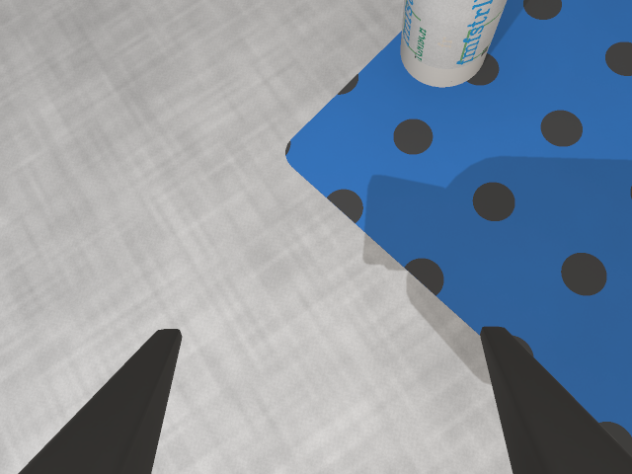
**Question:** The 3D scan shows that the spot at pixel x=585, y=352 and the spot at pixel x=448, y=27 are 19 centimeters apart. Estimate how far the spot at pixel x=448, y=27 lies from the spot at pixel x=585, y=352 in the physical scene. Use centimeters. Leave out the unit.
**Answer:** 19

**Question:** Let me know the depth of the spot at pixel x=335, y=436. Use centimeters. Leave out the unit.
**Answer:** 24.6

